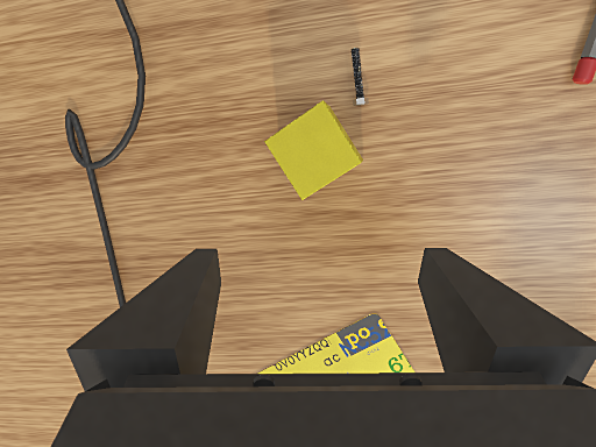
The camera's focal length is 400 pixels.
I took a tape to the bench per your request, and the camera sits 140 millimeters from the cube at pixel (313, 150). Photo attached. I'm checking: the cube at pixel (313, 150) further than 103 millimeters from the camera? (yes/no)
yes
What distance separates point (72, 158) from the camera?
185 millimeters
